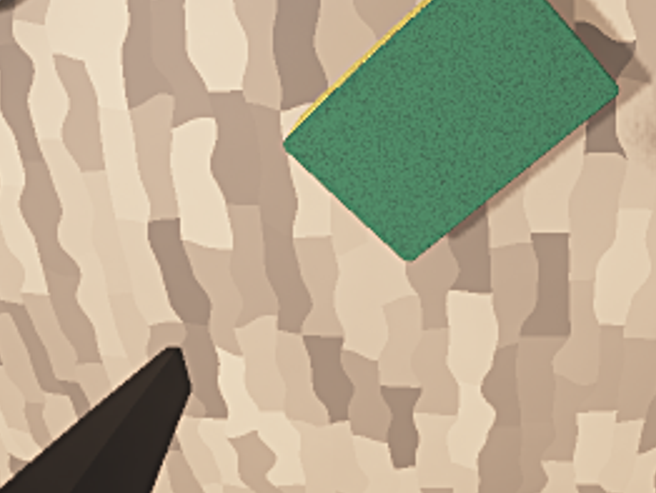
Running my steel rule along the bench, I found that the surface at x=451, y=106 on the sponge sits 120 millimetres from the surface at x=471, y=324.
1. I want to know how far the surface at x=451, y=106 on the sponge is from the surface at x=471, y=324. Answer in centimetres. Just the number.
12
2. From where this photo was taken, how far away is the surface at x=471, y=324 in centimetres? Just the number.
32.3
